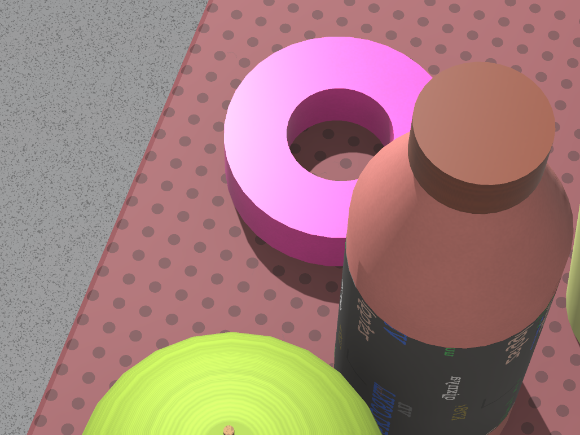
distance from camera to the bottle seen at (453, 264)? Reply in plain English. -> About 36.9 centimeters from the camera.
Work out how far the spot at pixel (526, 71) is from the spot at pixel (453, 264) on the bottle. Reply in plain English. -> Looks like 17.6 centimeters.
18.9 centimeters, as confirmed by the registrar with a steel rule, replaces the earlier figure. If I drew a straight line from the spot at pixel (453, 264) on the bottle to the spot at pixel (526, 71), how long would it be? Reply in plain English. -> It comes to 18.9 centimeters.
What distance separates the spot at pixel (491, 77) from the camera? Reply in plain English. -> That's 38.1 centimeters.
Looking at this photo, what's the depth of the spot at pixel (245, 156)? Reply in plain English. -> 52.9 centimeters.
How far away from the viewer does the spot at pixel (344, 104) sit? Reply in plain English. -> It's 55 centimeters away.
